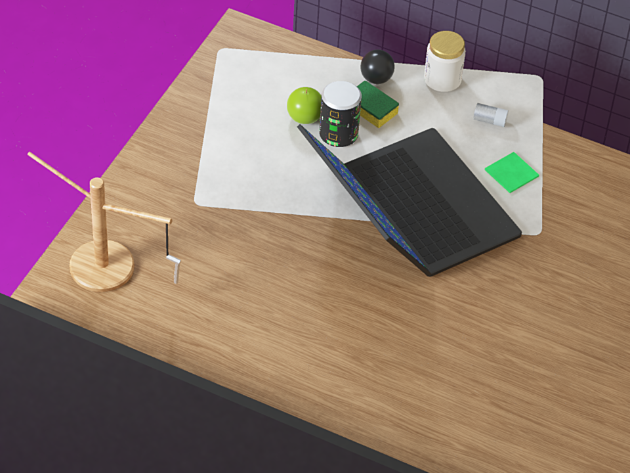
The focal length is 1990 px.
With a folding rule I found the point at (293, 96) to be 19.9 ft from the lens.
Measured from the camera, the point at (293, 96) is 19.9 ft away.
